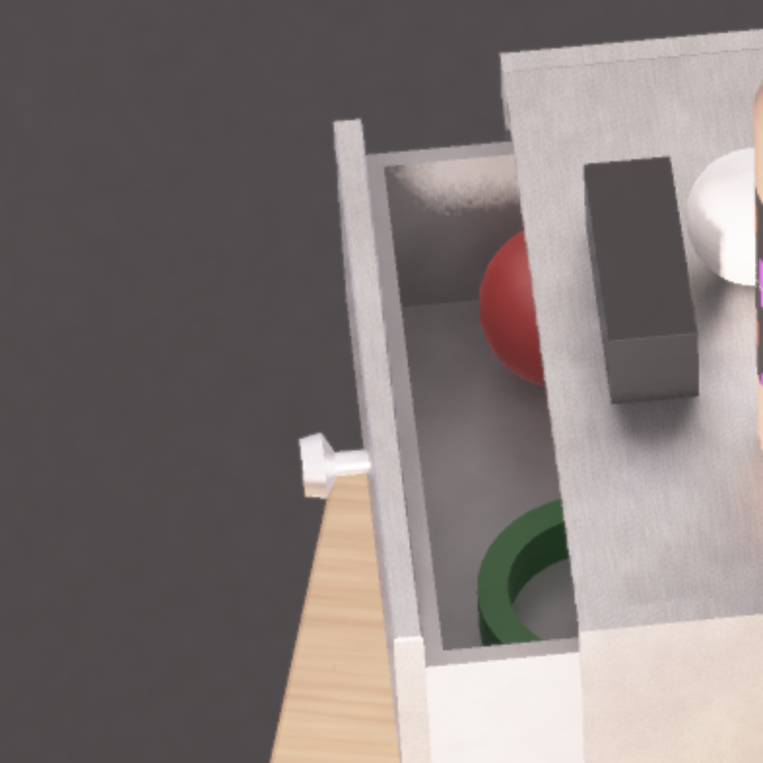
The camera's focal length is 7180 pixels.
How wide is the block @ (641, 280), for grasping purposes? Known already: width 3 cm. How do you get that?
Actual size = 3.0 cm, as given
So the width is 3.0 cm.
